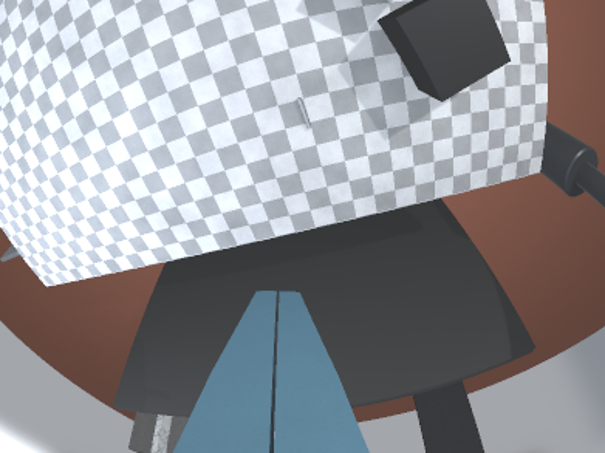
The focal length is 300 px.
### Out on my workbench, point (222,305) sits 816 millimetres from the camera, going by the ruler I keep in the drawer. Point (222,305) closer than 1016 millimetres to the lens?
Yes

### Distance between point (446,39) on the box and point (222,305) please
814 millimetres

